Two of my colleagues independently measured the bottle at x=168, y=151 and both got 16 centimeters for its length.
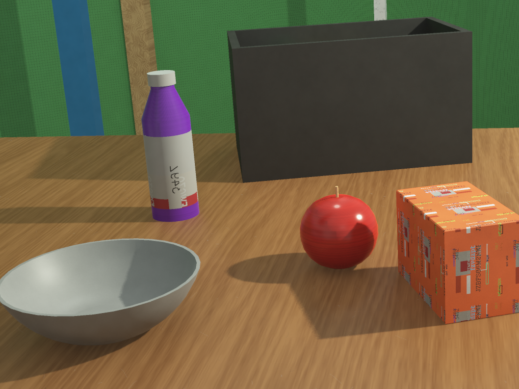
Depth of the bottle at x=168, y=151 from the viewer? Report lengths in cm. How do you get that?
Physical span = 16.0 cm (as stated)
Opposite edges: (160, 70), (176, 221)
Span in the image = sqrt((176 - 160)**2 + (221 - 70)**2) = 152 px
Focal length ~ 870 px
Depth = focal length * physical span / span in the image = 870 * 16.0 / 152 = 91.6 cm
